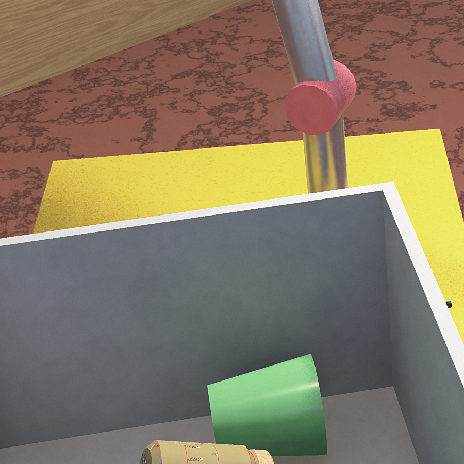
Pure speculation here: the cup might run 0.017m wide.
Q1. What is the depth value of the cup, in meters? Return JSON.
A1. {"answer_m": 1.107}

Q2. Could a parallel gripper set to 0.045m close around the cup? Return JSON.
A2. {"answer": false}

